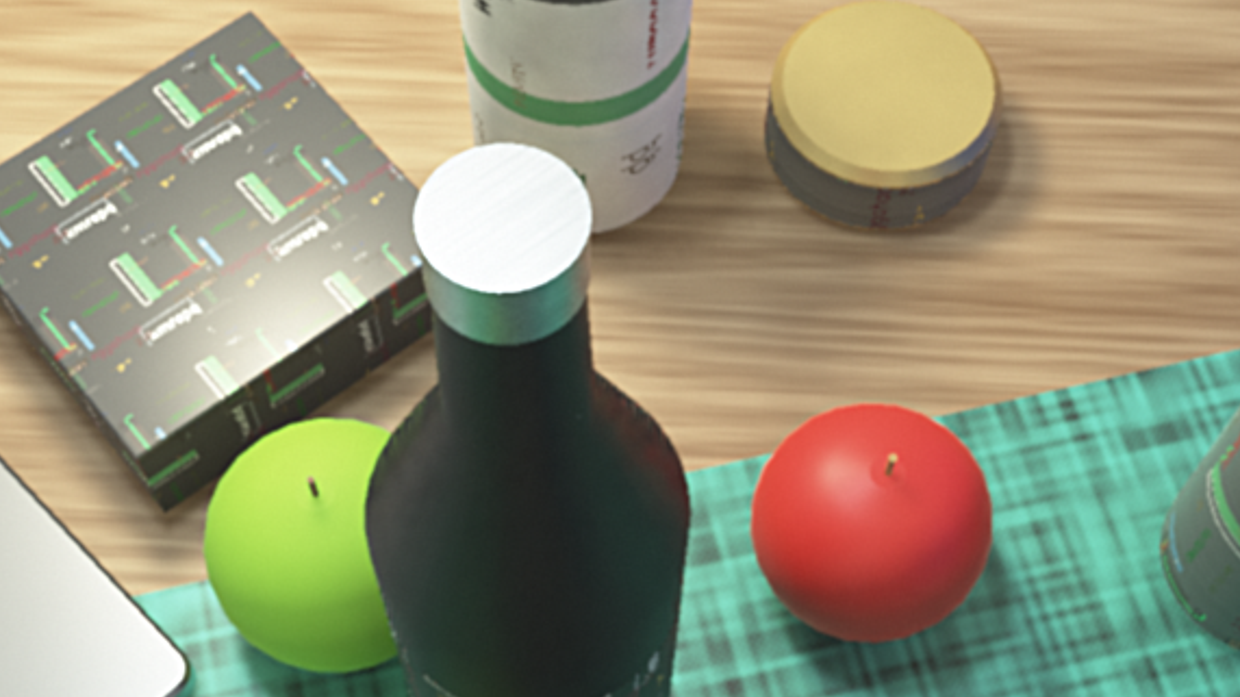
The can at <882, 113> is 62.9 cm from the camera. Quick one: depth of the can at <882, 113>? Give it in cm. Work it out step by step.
Distance ≈ 62.9 cm, as given
Answer: 62.9 cm
